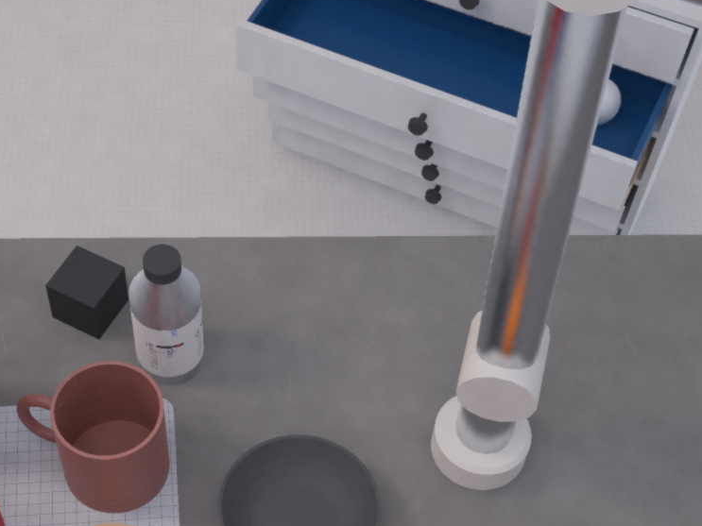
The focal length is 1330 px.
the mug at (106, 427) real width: 9.3 cm
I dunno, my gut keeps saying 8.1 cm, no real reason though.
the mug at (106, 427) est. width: 9.3 cm
